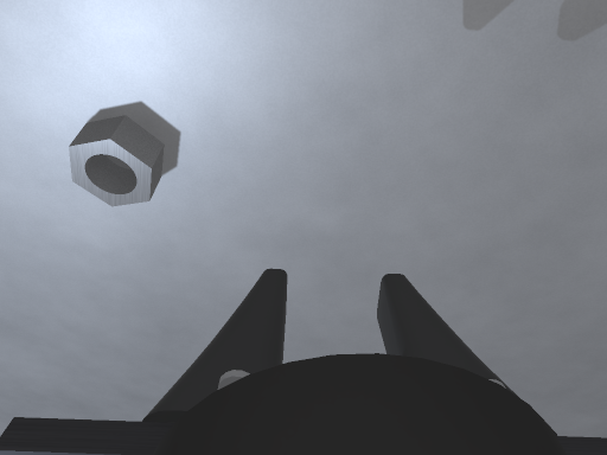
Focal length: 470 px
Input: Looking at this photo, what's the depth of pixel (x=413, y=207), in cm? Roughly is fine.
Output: Approximately 21 cm
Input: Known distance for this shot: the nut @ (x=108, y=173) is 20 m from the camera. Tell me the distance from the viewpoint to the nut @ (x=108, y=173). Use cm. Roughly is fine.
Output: That 20 m doesn't fit this picture. I'd estimate 20 cm.
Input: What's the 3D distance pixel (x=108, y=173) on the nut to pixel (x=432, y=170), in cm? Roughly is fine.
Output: Approximately 14 cm
